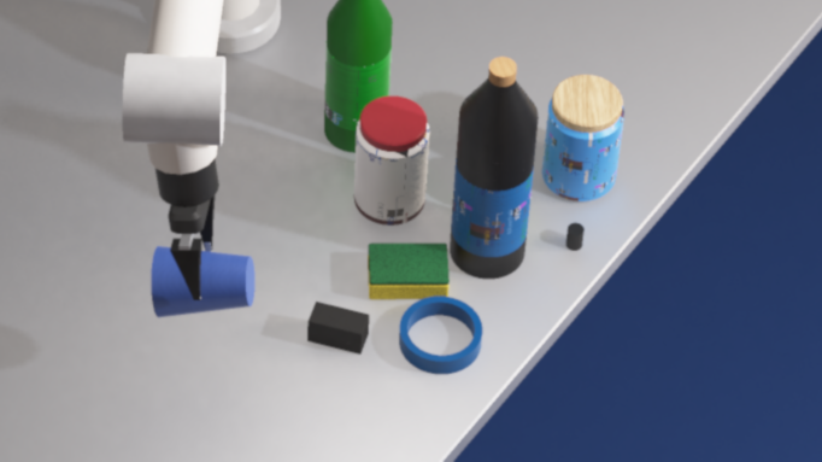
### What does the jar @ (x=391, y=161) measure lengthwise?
0.16 m or so.

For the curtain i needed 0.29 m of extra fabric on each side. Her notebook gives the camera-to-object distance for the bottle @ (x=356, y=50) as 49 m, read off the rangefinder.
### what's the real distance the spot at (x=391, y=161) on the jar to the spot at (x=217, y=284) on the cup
Just about 0.31 m.

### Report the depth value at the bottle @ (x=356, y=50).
Roughly 3.71 m. The 49 m figure must have the wrong number or unit.

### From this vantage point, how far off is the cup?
Maybe 3.47 m.

